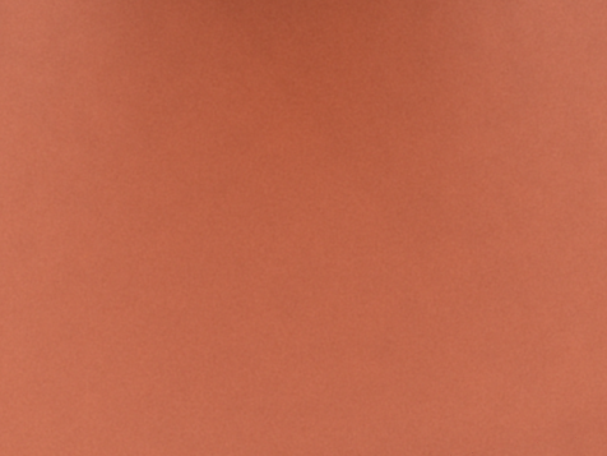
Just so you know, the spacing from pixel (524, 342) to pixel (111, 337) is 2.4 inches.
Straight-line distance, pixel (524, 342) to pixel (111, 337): 2.4 inches.
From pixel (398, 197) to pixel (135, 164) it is 1.6 inches.
